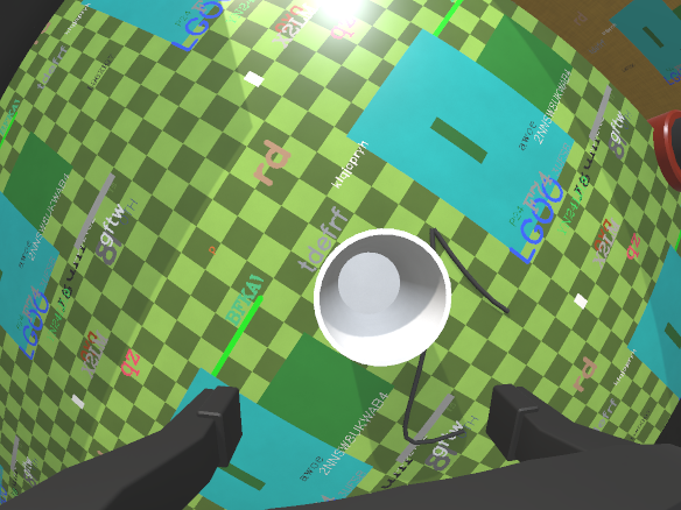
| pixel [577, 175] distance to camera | 26.6 centimeters |
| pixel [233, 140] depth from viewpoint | 25.8 centimeters |
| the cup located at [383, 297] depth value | 26 centimeters |
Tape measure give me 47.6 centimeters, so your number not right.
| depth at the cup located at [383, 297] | 47.6 centimeters |
